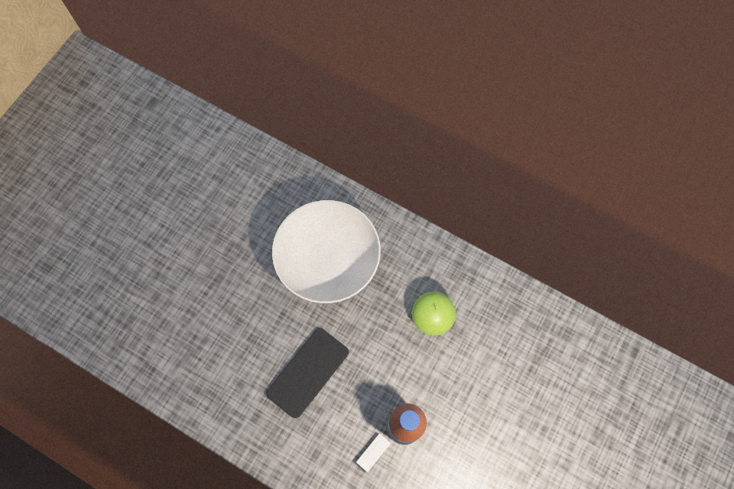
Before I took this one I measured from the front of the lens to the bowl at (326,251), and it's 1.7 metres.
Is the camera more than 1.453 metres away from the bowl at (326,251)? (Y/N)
Y.

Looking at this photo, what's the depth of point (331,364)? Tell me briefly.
It's 1.606 metres away.

